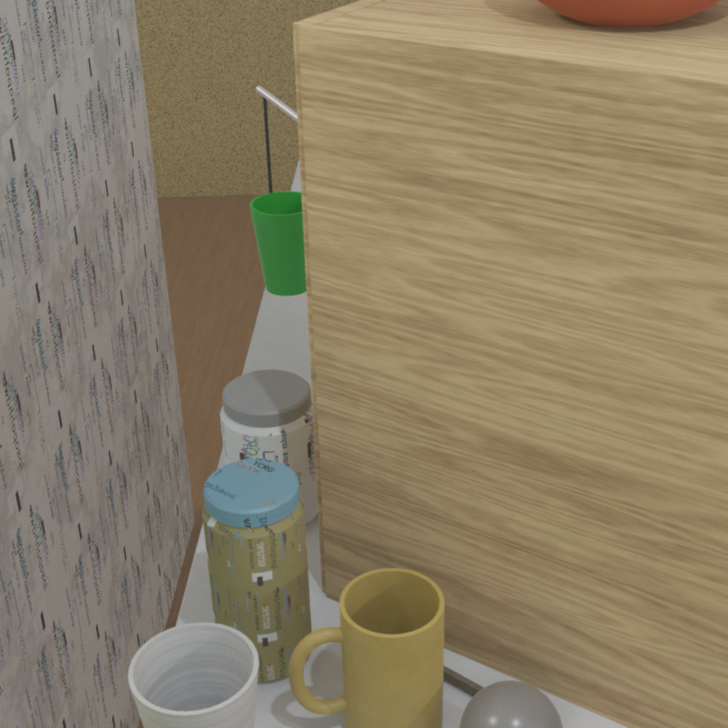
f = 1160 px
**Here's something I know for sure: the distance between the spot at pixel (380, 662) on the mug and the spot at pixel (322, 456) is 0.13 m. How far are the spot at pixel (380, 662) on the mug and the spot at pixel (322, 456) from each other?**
0.13 m

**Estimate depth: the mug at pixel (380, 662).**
0.545 m

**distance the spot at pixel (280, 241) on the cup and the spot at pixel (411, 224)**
0.346 m

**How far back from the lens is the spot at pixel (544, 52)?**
0.472 m

